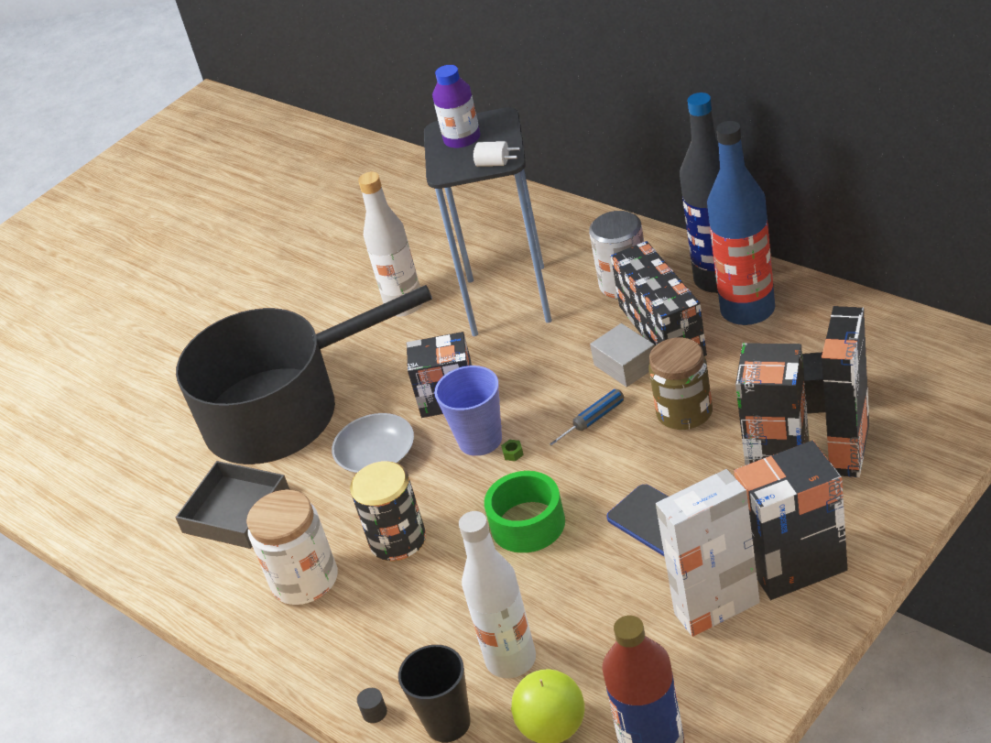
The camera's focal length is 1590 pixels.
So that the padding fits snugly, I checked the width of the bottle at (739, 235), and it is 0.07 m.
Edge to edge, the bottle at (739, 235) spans 0.07 m.
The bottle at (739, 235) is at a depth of 1.99 m.
